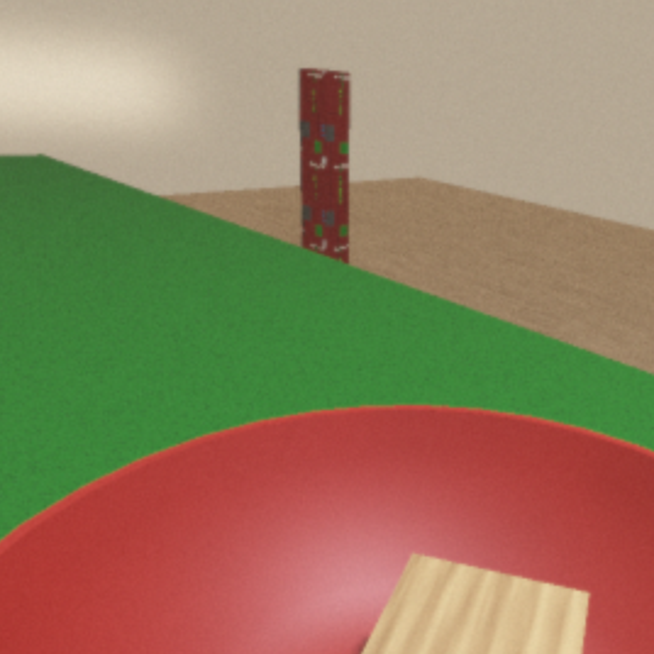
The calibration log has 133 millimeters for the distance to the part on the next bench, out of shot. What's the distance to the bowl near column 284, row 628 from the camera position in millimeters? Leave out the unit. 176
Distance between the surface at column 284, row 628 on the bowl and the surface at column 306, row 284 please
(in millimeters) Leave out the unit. 333
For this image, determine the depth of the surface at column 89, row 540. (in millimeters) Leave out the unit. 163
